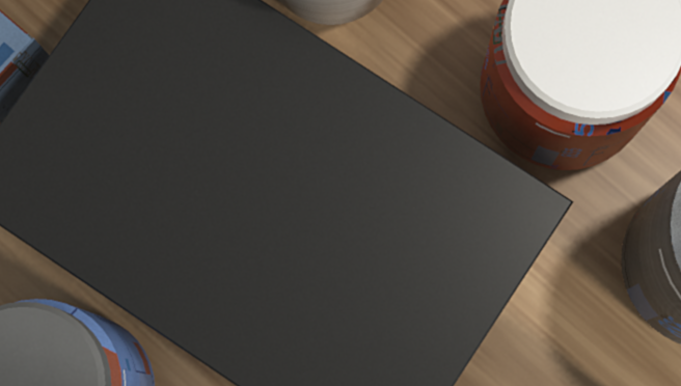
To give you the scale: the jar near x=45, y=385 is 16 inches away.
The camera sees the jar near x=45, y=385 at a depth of 16 inches.
